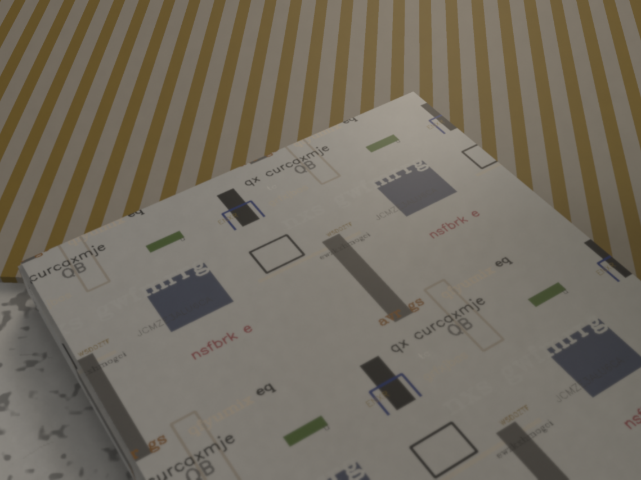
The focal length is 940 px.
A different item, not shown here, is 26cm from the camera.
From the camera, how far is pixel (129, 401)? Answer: 19.8cm
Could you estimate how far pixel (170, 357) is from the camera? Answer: 20.5cm
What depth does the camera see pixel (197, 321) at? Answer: 21.2cm
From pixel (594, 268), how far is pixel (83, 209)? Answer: 13.3cm
